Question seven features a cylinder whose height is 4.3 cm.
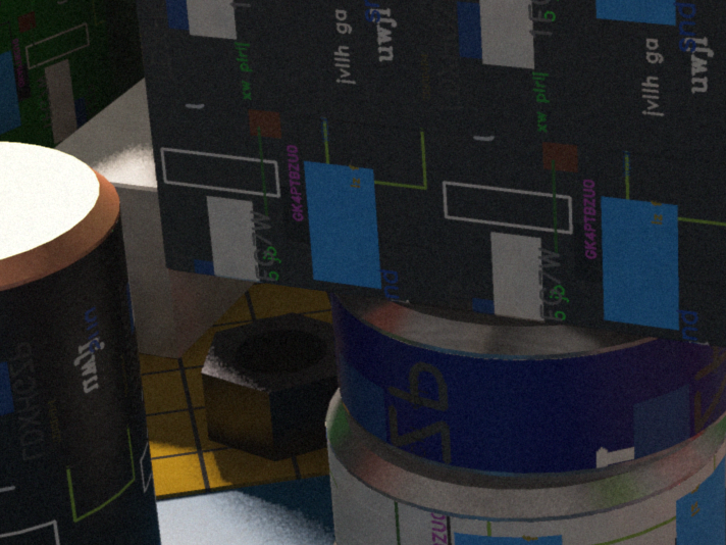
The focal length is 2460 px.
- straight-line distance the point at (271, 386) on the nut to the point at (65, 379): 12 cm.
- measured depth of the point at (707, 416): 48.8 cm.
